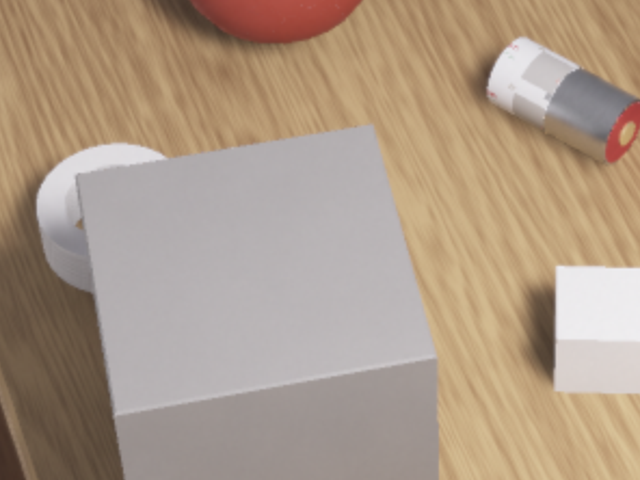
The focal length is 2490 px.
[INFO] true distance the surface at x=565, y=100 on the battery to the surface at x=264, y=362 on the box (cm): 20.7
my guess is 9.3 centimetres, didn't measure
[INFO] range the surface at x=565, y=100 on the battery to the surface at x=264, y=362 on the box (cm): 20.7
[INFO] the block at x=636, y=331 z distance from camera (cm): 78.1
